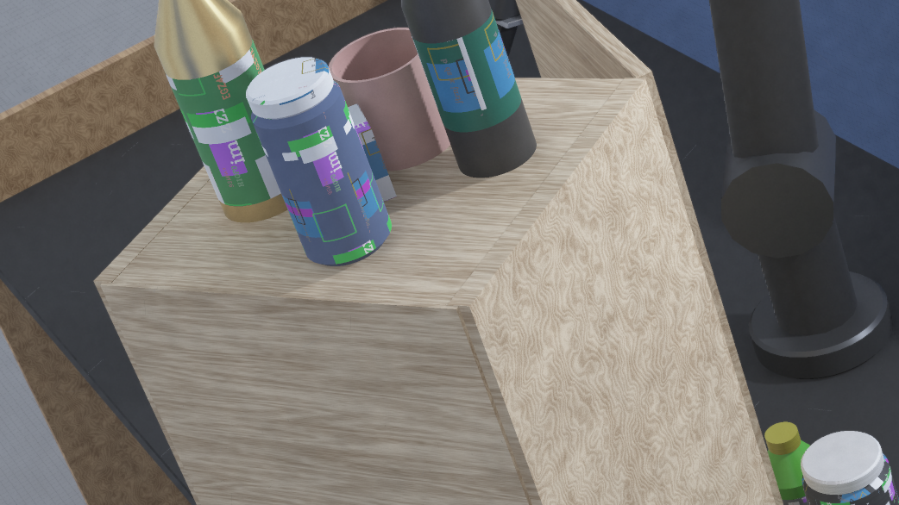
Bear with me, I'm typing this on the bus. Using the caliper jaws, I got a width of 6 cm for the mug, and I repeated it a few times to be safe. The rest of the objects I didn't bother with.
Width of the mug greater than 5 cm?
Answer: yes
